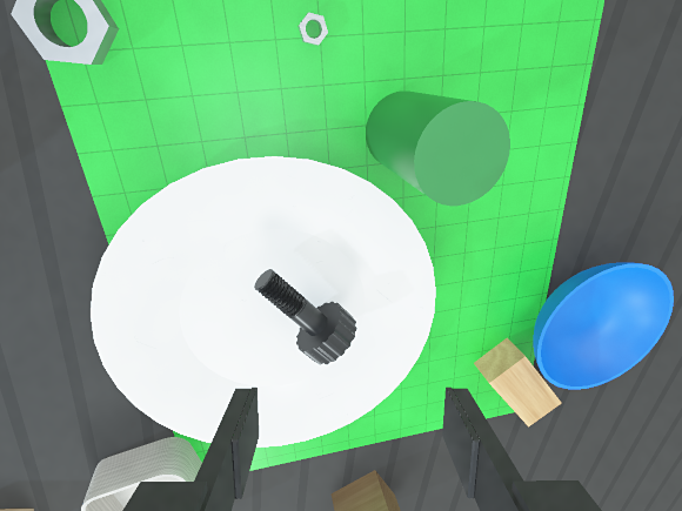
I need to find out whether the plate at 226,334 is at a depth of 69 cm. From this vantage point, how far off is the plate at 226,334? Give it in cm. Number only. 27
